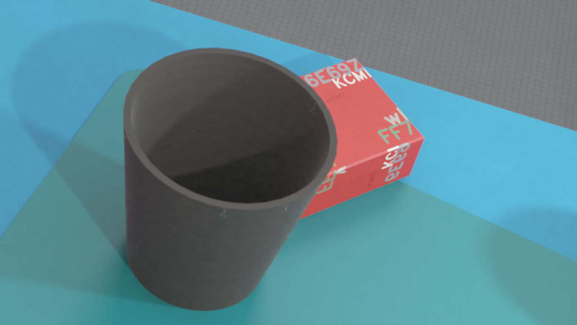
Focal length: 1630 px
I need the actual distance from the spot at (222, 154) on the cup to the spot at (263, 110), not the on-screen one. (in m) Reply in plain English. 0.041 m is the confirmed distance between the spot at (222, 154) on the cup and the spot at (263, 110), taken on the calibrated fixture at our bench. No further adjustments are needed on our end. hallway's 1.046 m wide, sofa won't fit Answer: No need to estimate: it's 0.041 m.
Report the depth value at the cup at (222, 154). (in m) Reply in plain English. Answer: 0.91 m.
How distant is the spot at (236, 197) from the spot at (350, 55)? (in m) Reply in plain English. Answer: Straight line: 1.668 m.
